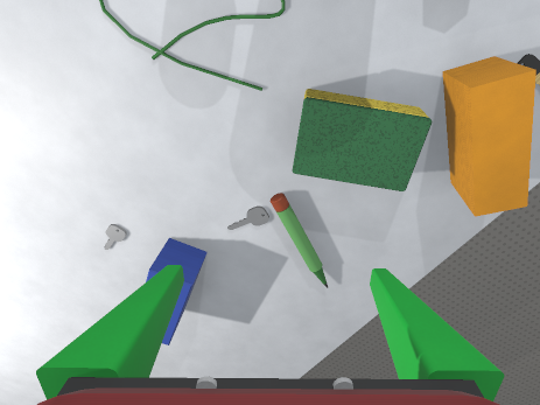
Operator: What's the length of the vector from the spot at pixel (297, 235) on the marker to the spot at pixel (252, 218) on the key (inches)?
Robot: roughly 2.2 inches
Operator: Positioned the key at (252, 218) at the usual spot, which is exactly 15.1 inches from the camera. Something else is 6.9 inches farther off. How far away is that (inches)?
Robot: 22 inches
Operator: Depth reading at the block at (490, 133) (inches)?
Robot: roughly 9.4 inches
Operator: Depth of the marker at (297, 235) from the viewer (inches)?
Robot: roughly 14.6 inches
